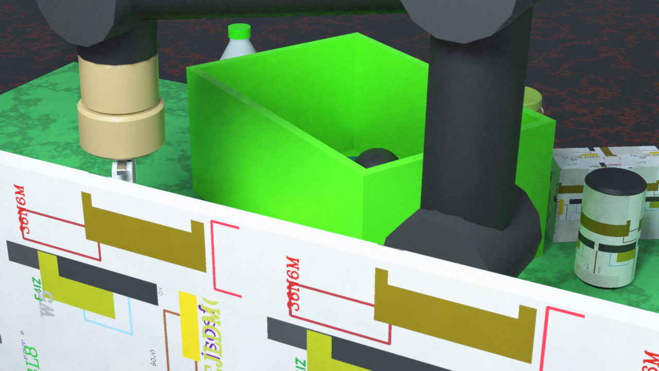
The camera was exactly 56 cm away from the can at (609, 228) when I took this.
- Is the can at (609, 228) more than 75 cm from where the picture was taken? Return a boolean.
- false
